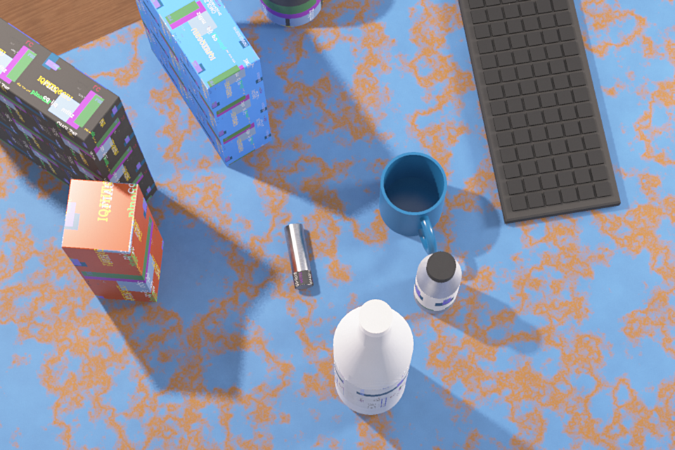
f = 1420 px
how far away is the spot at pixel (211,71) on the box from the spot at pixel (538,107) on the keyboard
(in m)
0.41 m

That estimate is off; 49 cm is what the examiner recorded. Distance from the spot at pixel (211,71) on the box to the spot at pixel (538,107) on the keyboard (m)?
0.49 m

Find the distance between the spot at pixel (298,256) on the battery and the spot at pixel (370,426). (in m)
0.24 m

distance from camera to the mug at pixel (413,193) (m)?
1.89 m

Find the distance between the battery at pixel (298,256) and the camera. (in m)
1.84 m

